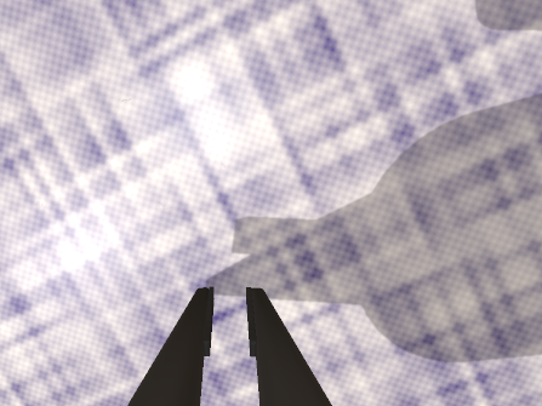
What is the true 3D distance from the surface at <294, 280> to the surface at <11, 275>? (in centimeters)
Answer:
8.8cm
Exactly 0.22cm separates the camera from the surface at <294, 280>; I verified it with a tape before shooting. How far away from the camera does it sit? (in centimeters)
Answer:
That 0.22cm doesn't fit this picture. I'd estimate 10cm.
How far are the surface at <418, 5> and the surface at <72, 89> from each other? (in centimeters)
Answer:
9.3cm
